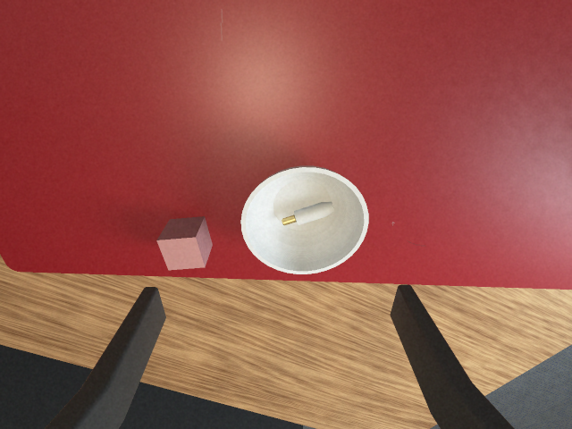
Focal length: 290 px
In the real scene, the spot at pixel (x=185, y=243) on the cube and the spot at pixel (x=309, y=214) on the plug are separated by 4 inches, point to point.
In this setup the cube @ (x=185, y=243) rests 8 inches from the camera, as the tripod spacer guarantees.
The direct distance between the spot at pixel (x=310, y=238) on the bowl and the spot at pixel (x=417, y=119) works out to 4 inches.
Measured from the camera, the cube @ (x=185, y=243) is 8 inches away.
